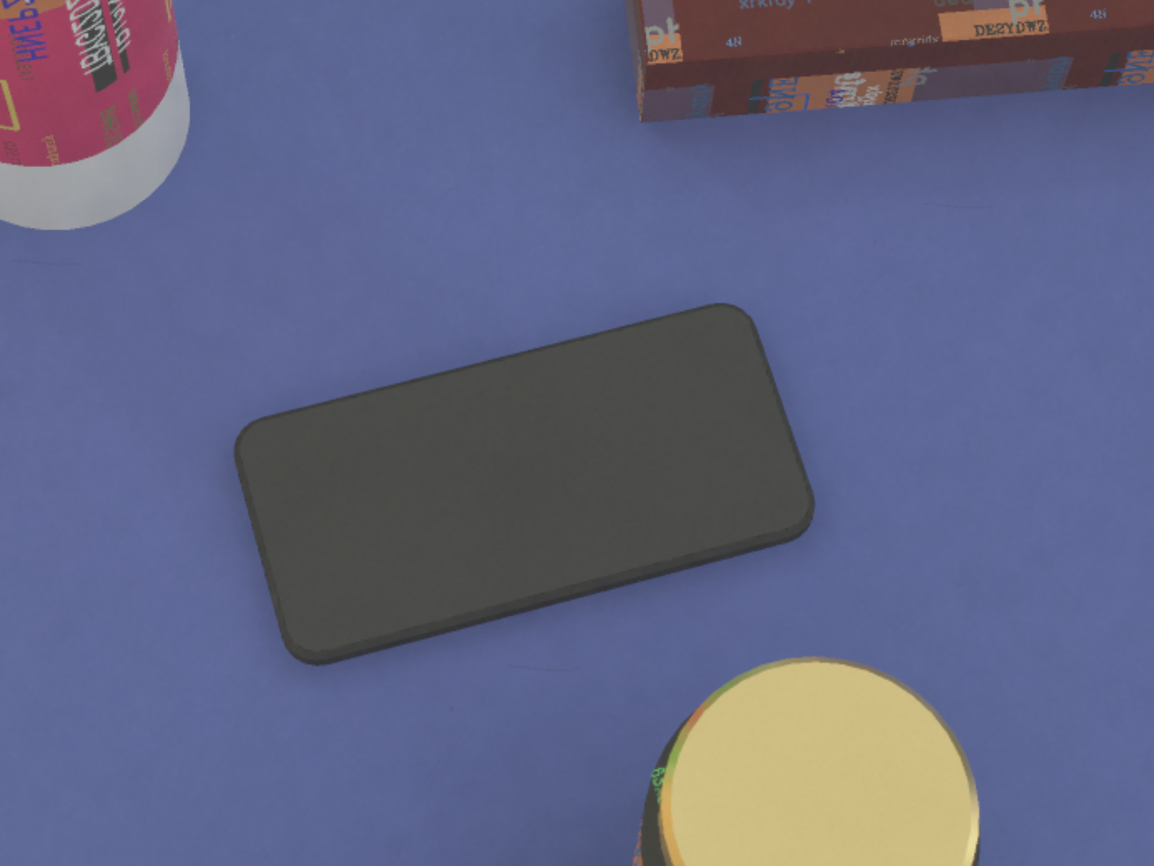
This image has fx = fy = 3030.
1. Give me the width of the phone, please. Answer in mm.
Close to 74 mm.
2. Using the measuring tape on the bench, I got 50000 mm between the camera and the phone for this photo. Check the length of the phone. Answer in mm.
Around 153 mm long.
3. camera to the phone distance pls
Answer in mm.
I think there's been a mix-up: it looks like 848 mm, not 50000 mm.
